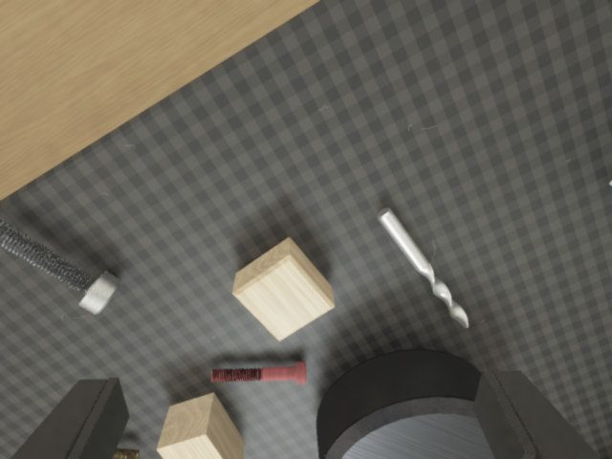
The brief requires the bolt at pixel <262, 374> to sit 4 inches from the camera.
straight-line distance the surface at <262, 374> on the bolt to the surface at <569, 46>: 7 inches
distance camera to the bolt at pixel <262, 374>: 7 inches
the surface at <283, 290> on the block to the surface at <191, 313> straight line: 2 inches
